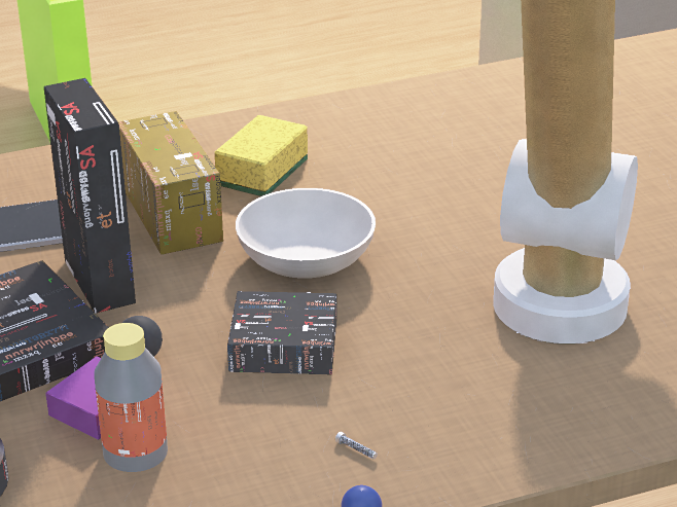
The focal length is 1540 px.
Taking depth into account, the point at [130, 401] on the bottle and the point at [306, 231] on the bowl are 370 mm apart.
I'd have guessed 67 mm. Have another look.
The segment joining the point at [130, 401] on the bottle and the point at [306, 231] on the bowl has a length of 370 mm.
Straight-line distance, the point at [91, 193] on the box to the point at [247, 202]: 256 mm.
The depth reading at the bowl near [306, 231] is 1463 mm.
